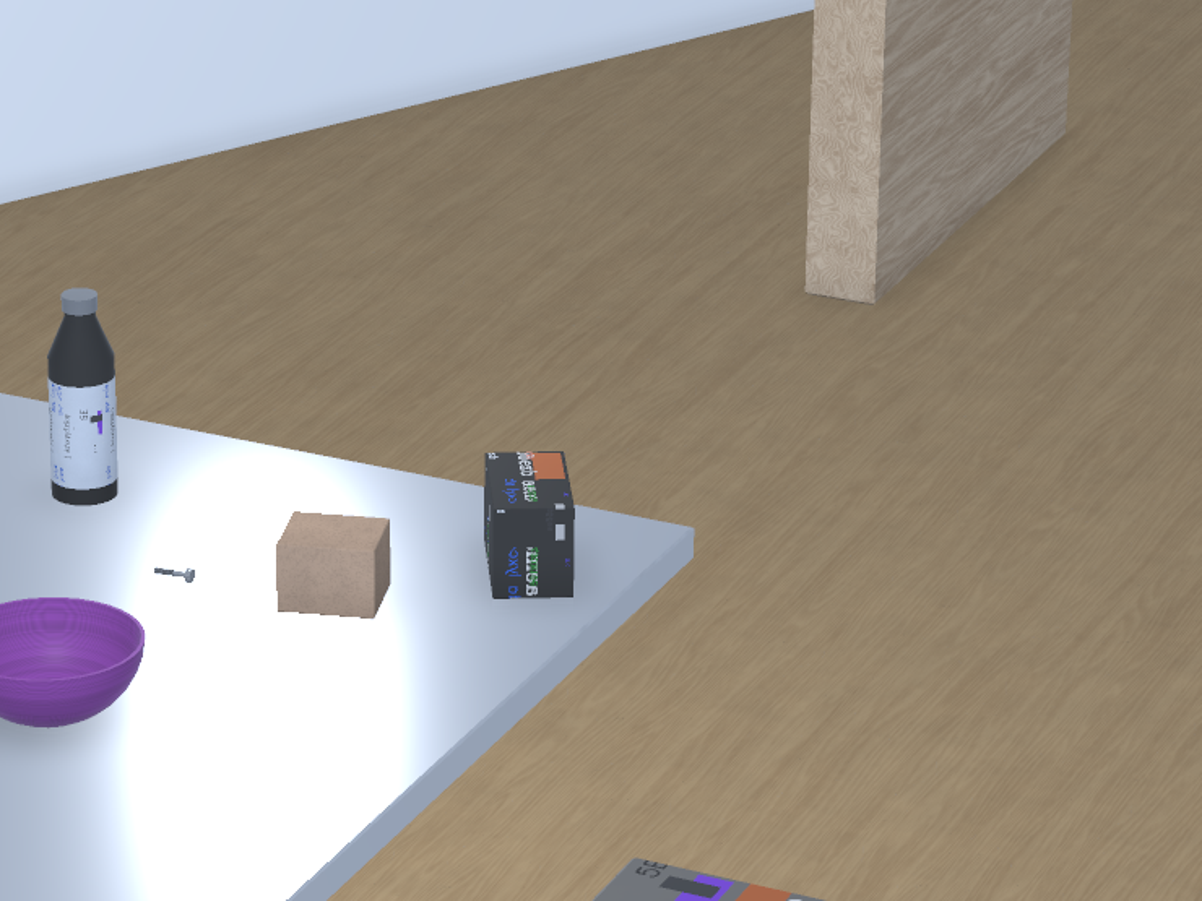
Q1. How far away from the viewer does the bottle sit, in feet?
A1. 13.2 feet

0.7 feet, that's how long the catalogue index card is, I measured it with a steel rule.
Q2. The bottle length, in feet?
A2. 0.6 feet

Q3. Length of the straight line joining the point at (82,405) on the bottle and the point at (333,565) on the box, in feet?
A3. 1 foot

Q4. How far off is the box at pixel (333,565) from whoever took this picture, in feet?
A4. 12.6 feet

